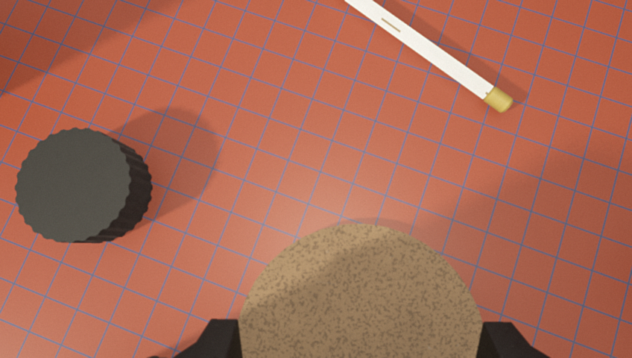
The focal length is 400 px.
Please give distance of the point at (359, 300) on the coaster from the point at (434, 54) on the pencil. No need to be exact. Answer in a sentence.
The 3D distance between the point at (359, 300) on the coaster and the point at (434, 54) on the pencil comes to 11 cm.

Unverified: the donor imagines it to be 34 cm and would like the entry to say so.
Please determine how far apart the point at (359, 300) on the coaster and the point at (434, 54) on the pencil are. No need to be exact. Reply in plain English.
Straight-line distance, the point at (359, 300) on the coaster to the point at (434, 54) on the pencil: 11 cm.

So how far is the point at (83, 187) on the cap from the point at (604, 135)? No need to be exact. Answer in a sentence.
As the crow flies, the point at (83, 187) on the cap to the point at (604, 135) is 22 cm.

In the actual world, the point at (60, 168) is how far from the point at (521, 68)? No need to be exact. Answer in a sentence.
The straight-line distance between the point at (60, 168) and the point at (521, 68) is 20 cm.

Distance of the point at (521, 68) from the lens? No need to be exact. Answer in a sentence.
The distance from the camera to the point at (521, 68) is 18 cm.

